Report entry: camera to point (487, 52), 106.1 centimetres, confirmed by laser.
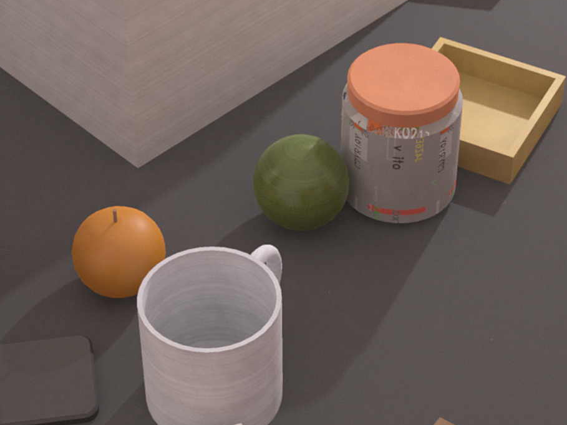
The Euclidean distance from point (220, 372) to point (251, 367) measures 1.7 centimetres.
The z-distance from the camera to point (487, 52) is 106.1 centimetres.
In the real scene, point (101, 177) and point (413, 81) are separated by 20.2 centimetres, point to point.
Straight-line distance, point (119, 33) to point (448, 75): 18.7 centimetres.
